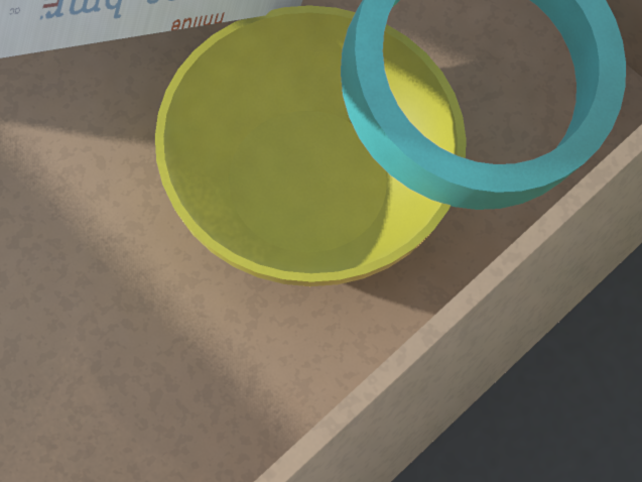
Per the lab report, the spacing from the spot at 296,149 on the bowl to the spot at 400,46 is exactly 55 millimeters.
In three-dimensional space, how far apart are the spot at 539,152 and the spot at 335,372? 117 millimeters
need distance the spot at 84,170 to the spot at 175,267 I get 53 millimeters.
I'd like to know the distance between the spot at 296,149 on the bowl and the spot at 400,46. 55 millimeters, as you mentioned.
